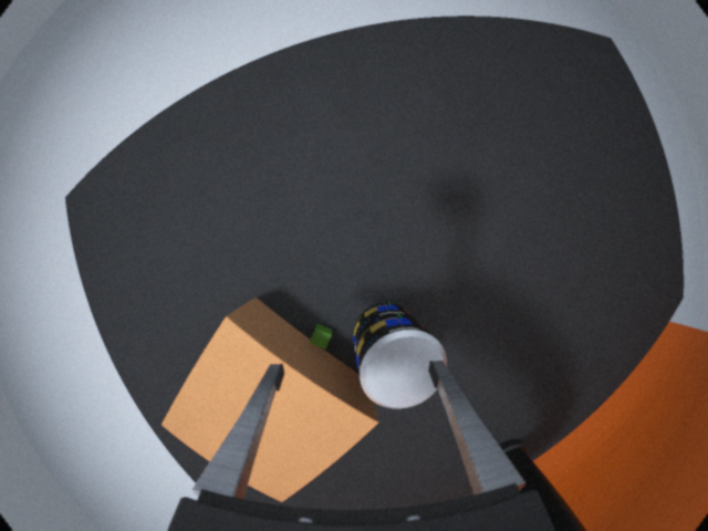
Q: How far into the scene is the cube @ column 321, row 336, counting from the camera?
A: roughly 28.7 cm
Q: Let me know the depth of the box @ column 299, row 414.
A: roughly 22 cm
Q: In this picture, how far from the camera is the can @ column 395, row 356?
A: roughly 19.9 cm
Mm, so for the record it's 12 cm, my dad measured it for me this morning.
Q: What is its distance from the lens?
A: 12 cm
